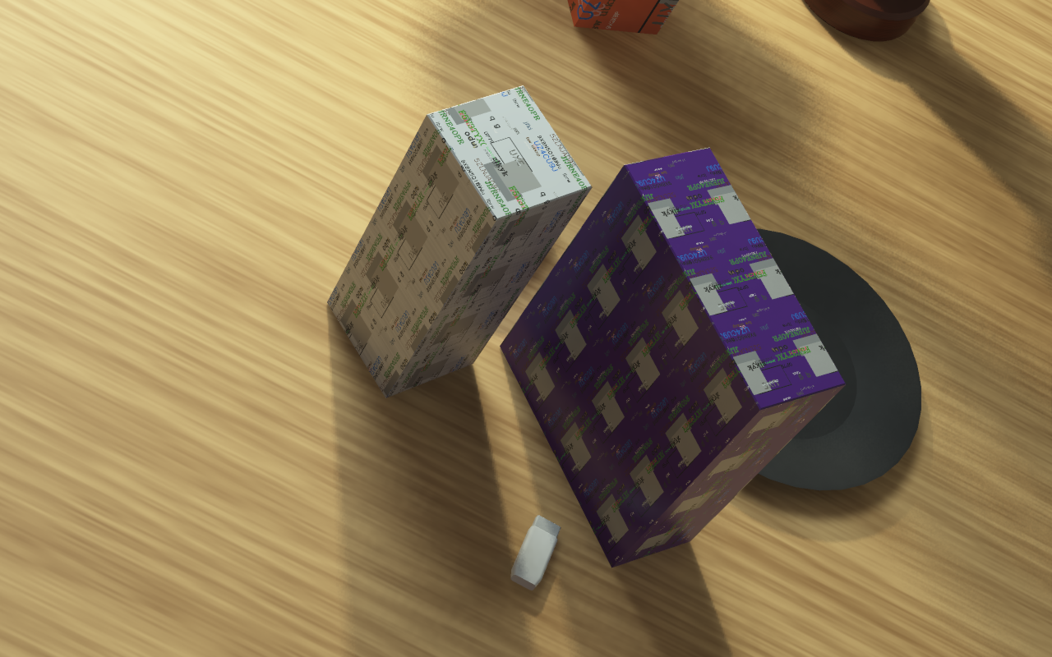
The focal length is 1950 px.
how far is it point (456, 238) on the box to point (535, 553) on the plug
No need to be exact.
approximately 22 centimetres
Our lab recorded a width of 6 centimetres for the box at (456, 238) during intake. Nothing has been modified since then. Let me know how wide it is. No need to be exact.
6 centimetres
